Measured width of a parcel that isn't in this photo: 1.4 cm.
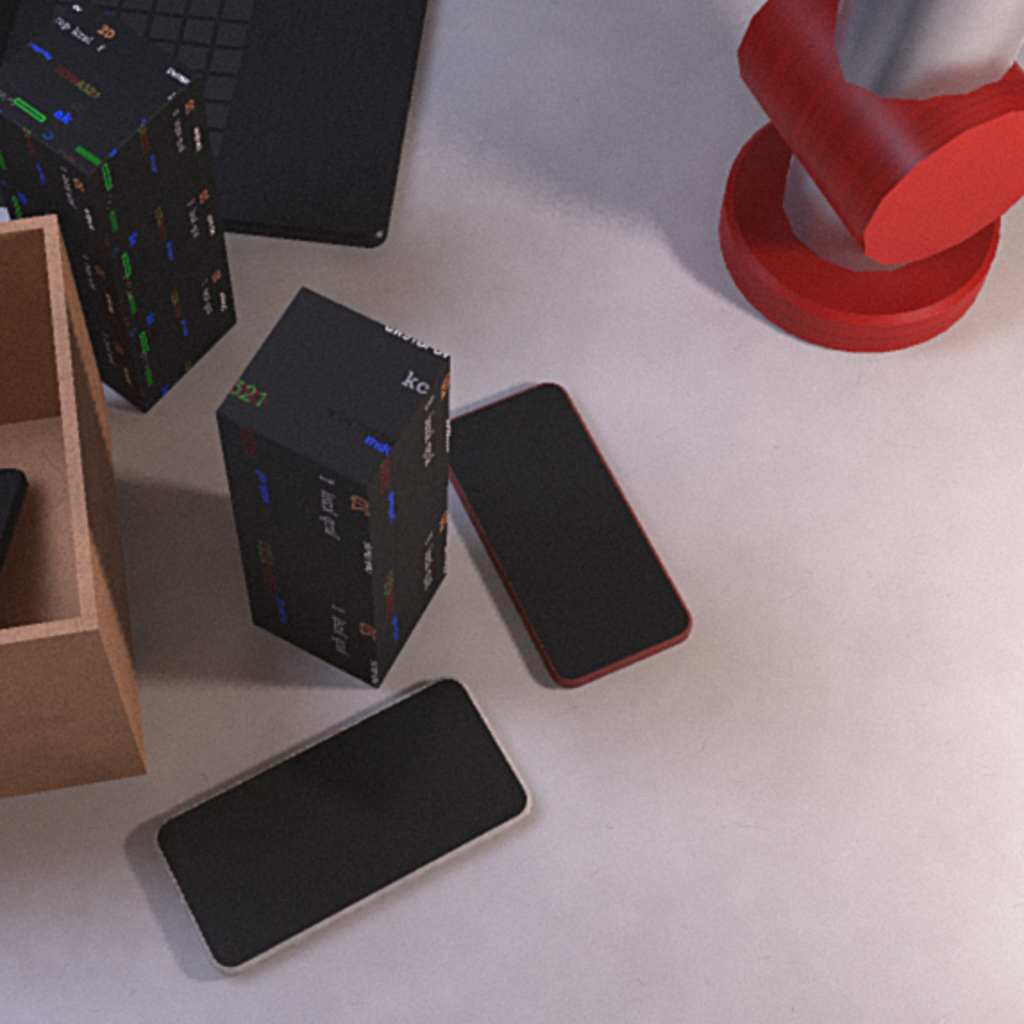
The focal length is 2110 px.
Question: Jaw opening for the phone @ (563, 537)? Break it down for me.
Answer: Depth ≈ 102.9 cm
Edge pixels: (496, 566), (626, 500)
Span in pixels = √((626 − 496)² + (566 − 500)²) = 146 px
Physical span = depth × span in pixels / focal length = 102.9 × 146 / 2110 = 7.1 cm
